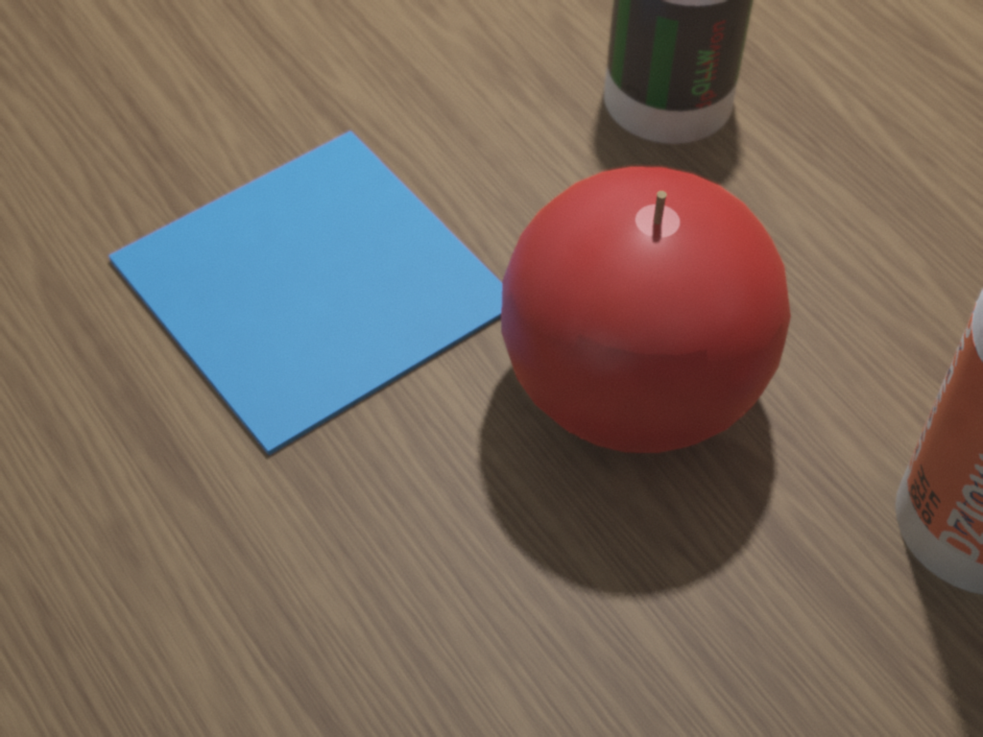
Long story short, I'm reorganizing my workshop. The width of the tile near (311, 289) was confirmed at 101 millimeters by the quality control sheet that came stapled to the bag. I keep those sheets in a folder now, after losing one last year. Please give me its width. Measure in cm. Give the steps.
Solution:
Physical size ≈ 10.1 cm (from the question)
No estimate is needed, so the answer is 10.1 cm.
